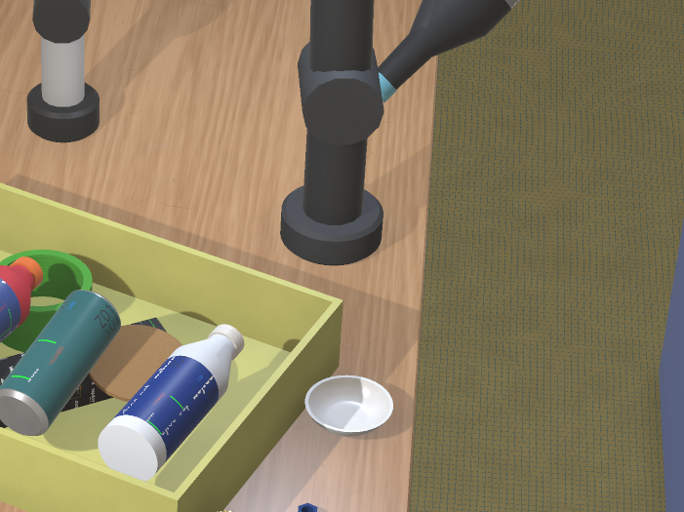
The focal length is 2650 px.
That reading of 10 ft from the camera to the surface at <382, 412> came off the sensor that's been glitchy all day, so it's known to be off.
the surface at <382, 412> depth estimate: 7.5 ft
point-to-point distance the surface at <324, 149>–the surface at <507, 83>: 6.7 ft
